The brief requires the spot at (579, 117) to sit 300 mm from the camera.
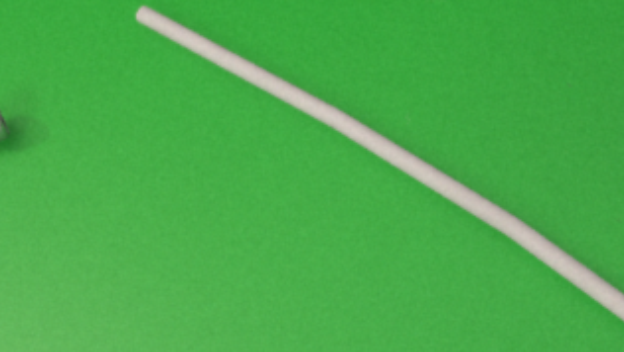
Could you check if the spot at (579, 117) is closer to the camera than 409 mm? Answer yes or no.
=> Yes
